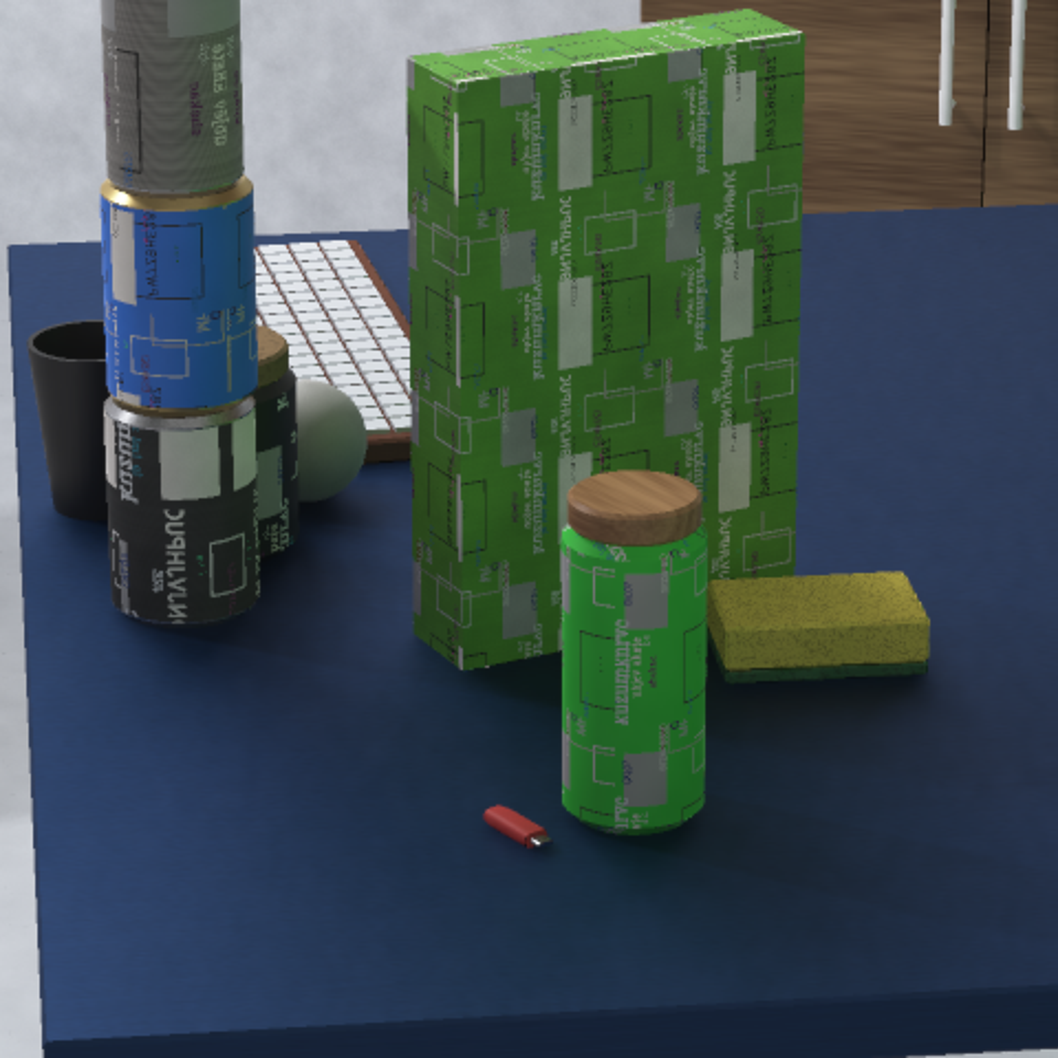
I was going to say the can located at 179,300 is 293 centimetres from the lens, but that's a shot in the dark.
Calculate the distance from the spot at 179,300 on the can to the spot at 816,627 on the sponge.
34 centimetres
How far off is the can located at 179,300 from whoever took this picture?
221 centimetres
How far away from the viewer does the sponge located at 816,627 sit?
219 centimetres
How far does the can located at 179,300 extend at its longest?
11 centimetres
